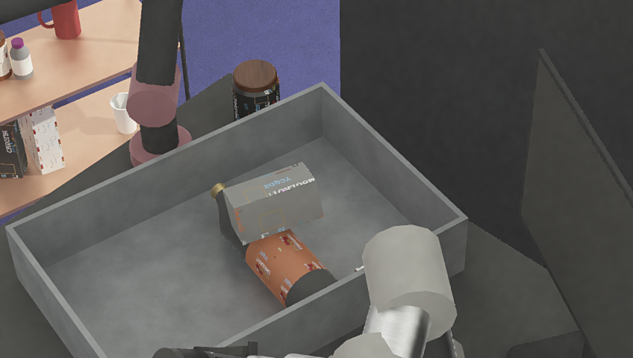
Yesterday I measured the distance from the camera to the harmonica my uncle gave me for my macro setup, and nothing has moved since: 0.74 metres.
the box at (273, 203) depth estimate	2.18 metres
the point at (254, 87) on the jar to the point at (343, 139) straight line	0.18 metres
